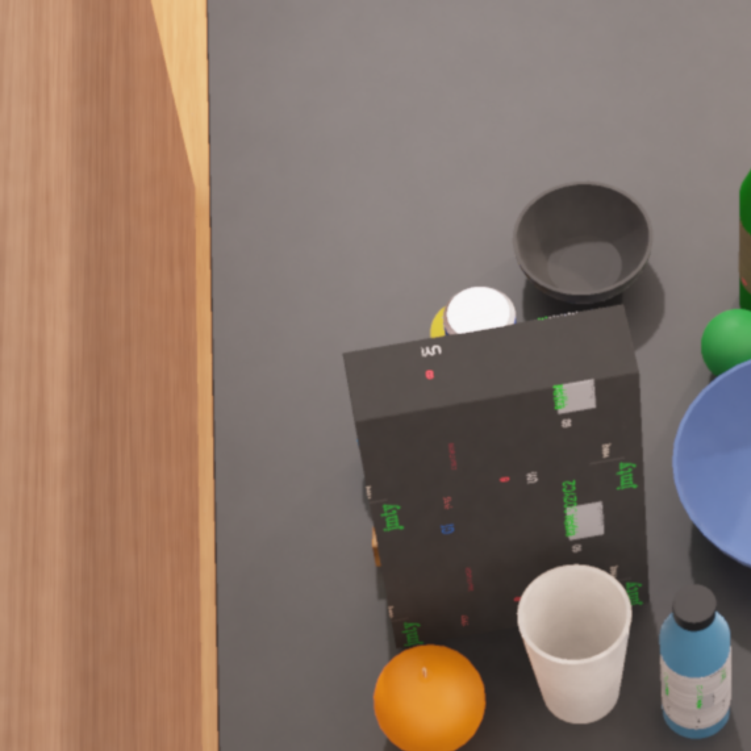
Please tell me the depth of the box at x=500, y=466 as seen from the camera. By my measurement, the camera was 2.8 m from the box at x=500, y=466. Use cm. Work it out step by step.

Depth = 280.0 cm, as given
Answer: 280.0 cm
